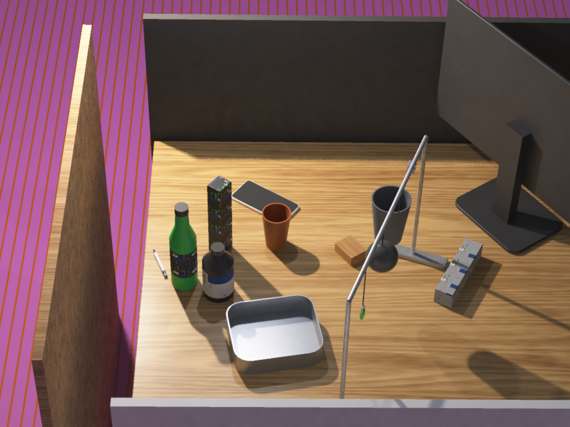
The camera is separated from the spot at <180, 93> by 347 centimeters.
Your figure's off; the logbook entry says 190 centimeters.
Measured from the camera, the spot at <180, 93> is 190 centimeters away.
